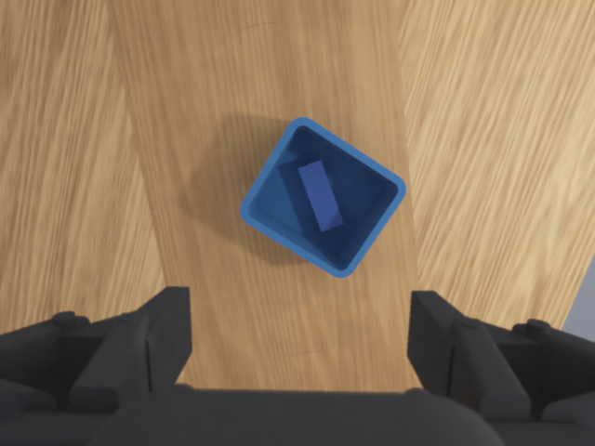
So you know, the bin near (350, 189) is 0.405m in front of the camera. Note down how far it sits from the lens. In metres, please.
0.405m
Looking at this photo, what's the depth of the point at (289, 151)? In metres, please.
0.399m
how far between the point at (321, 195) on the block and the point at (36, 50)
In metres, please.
0.328m
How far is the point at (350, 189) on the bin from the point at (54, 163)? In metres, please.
0.321m
